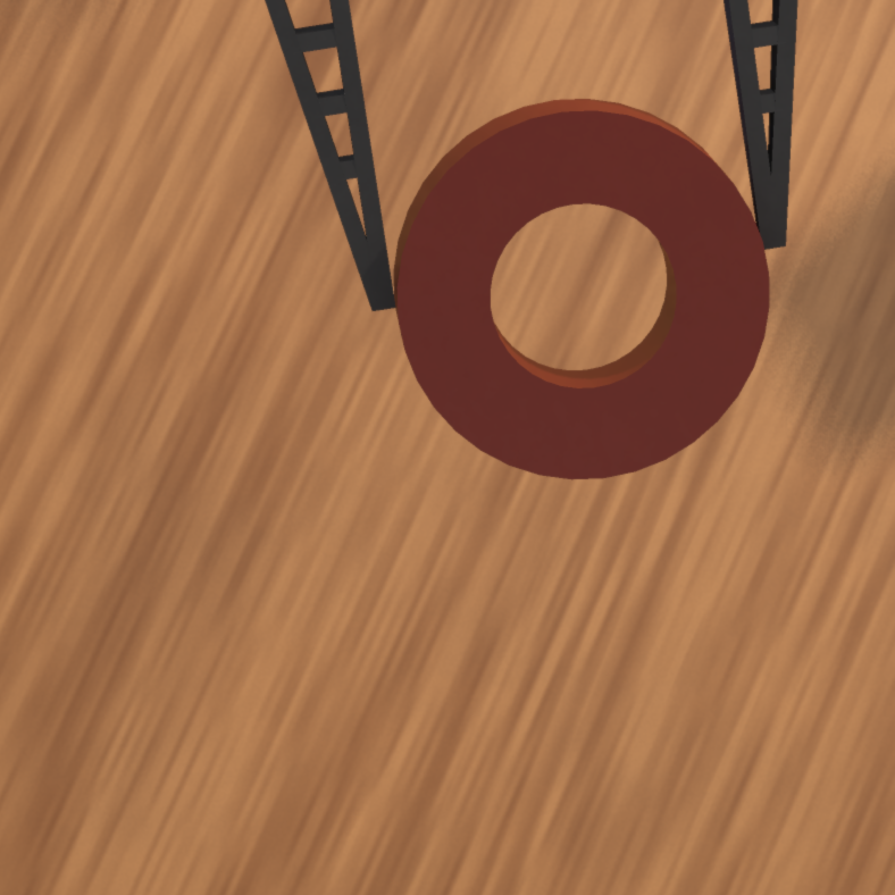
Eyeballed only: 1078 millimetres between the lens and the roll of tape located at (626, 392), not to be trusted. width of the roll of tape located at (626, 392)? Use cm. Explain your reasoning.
Distance ≈ 83.8 cm
Edges: (408, 357), (753, 219)
Size in the image = √((753 − 408)² + (357 − 219)²) = 372 px
Focal length ≈ 4880 px
True size = distance × size in the image / focal length = 83.8 × 372 / 4880 = 6.4 cm
